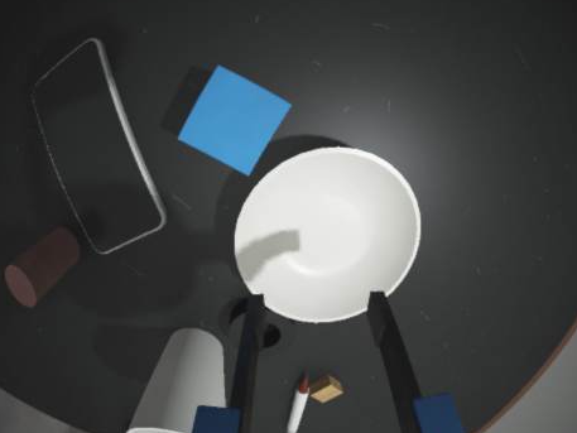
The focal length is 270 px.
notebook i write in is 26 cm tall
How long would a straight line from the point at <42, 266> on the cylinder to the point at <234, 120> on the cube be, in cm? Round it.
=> 17
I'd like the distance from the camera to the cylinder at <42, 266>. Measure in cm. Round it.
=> 14
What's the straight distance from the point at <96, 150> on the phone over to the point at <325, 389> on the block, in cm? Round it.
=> 31
